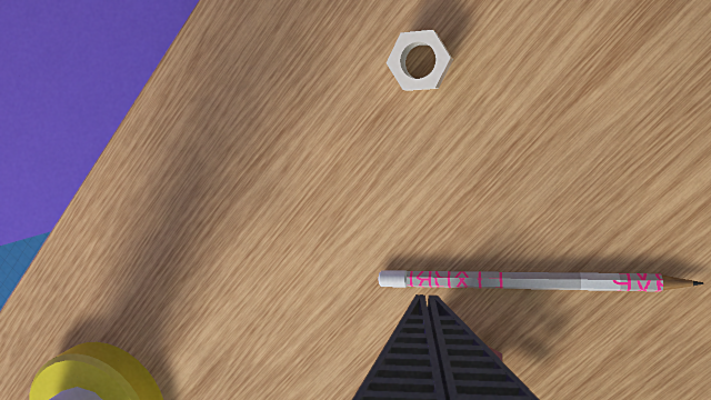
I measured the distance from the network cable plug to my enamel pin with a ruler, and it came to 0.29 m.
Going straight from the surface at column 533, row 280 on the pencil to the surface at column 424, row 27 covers 0.131 m.
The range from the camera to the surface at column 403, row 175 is 0.272 m.
